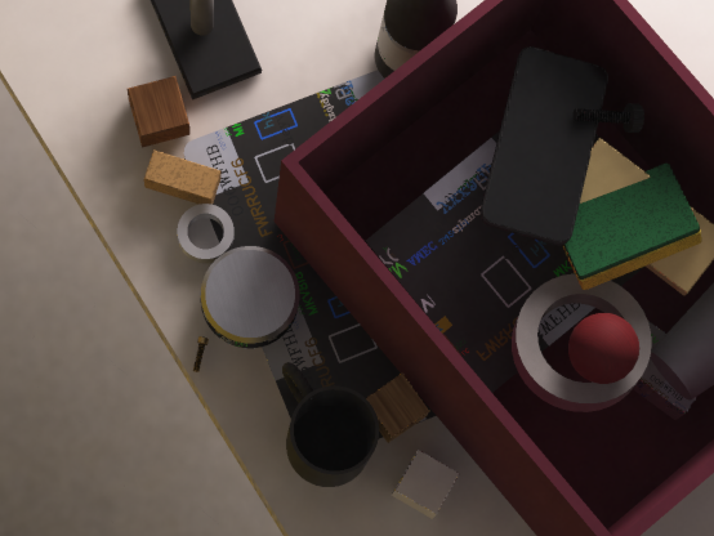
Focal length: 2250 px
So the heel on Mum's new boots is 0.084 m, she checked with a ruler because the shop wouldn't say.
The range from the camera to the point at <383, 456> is 1.94 m.
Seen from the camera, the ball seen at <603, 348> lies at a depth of 1.77 m.
